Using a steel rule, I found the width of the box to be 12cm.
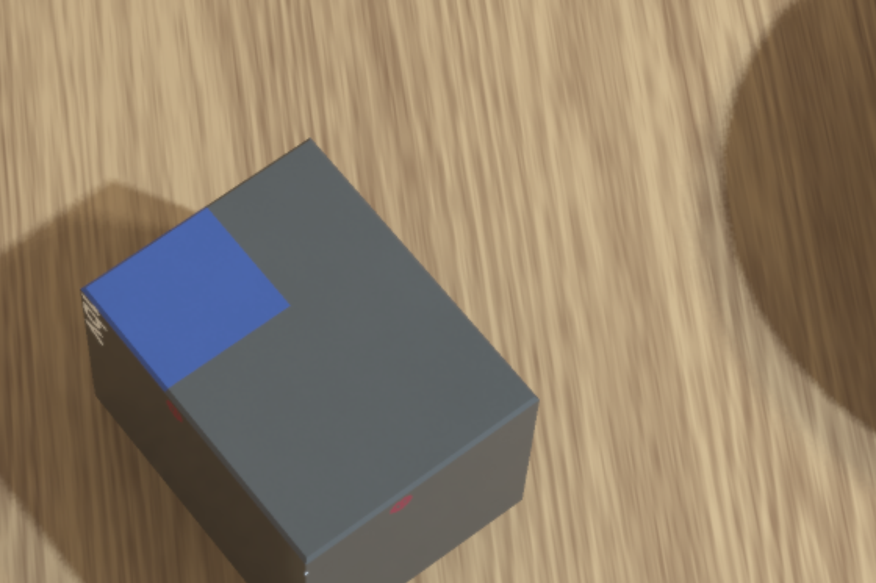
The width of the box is 12cm.
